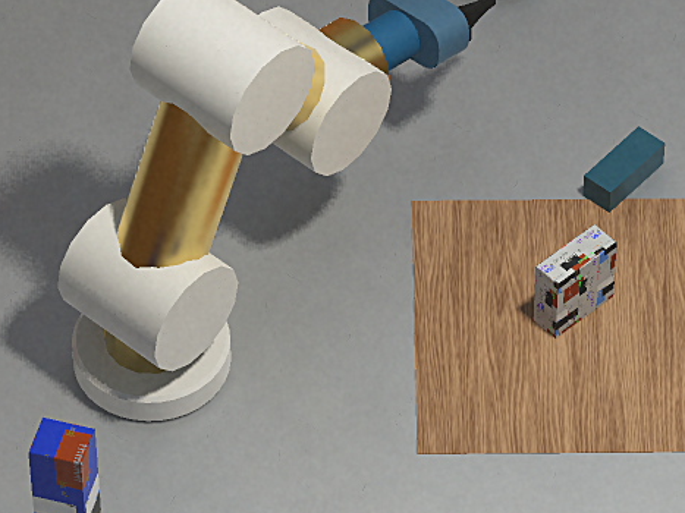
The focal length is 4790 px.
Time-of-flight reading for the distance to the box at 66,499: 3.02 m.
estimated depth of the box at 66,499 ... 3.02 m
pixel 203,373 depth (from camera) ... 3.16 m
